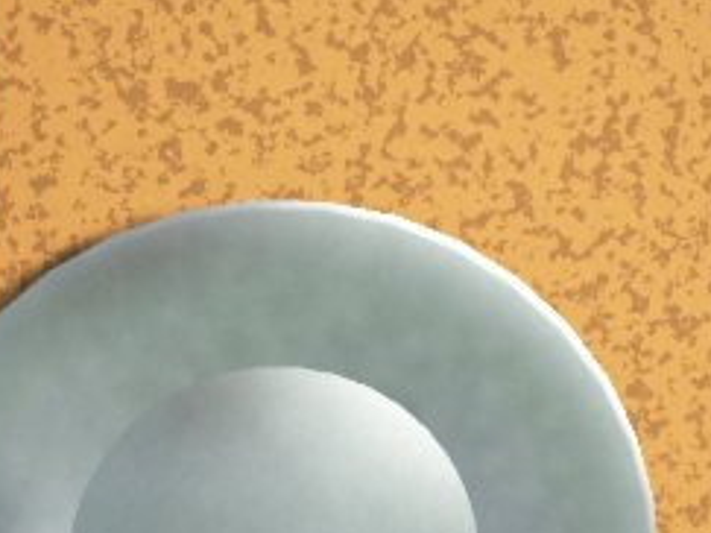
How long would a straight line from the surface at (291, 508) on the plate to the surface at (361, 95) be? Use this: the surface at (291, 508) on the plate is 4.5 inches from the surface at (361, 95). 4.5 inches
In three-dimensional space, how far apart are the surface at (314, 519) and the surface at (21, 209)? 4.6 inches
